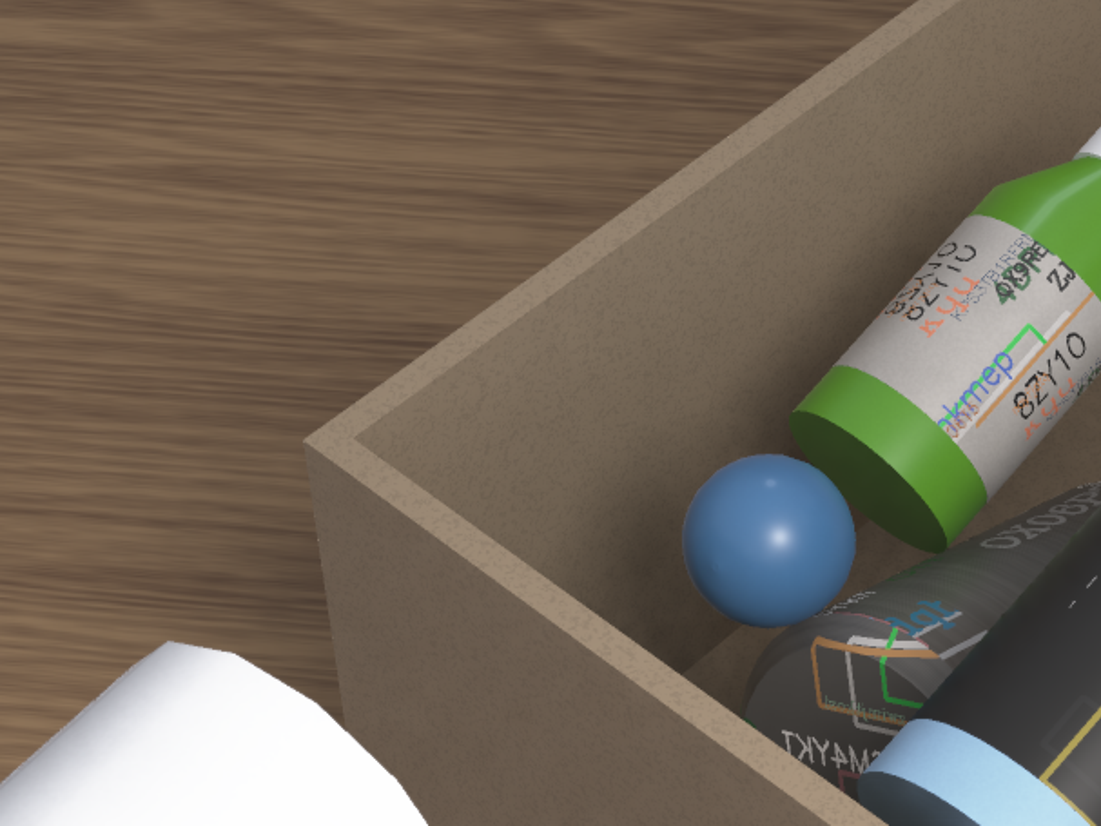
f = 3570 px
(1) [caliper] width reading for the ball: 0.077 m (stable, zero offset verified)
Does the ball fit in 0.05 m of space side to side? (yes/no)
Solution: no
